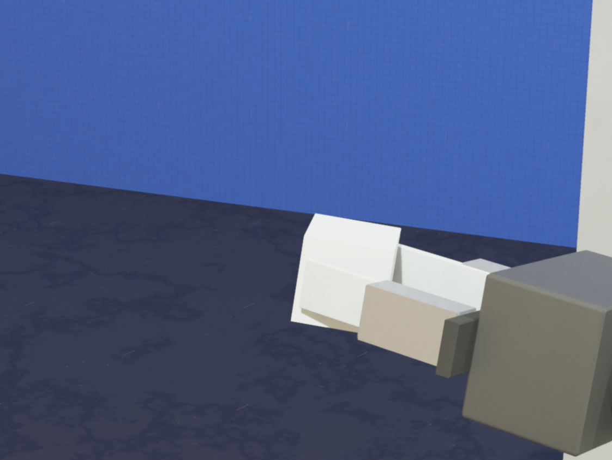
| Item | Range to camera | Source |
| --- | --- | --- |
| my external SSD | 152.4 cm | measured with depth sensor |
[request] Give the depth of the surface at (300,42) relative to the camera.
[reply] roughly 343.7 cm
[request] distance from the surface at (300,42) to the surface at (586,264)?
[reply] roughly 276.3 cm
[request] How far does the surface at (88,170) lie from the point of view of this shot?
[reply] roughly 367.5 cm
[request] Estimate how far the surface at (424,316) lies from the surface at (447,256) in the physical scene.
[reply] roughly 269.9 cm
